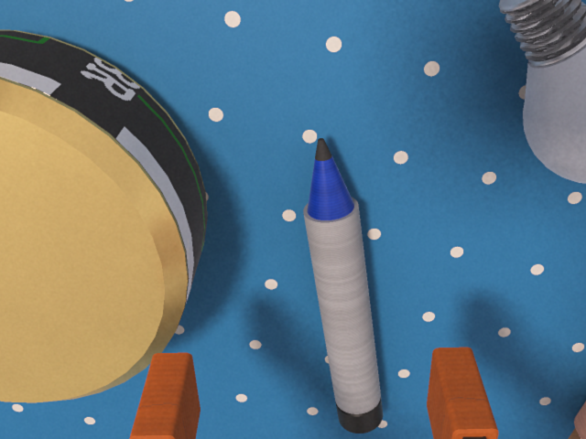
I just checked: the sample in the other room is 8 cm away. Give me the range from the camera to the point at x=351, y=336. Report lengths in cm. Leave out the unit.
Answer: 16.8
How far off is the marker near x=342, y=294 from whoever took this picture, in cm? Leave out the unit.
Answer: 16.1
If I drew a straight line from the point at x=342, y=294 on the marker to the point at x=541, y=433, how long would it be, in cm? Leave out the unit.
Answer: 9.4
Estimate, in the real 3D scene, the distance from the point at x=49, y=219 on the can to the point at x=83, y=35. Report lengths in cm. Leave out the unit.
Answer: 4.4
